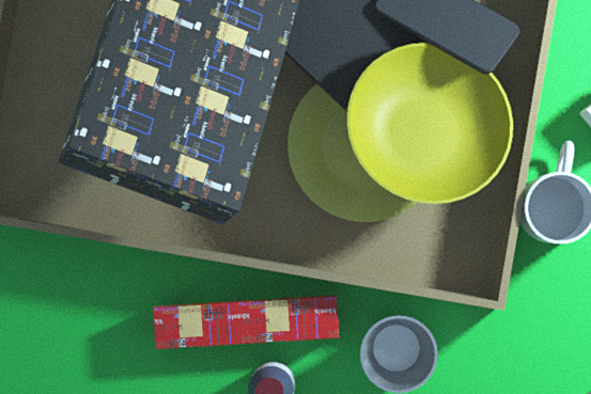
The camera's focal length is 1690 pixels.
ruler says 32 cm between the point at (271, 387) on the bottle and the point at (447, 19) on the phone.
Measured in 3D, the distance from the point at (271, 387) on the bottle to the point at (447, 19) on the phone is 32 cm.
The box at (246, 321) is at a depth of 136 cm.
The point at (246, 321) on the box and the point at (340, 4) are 26 cm apart.
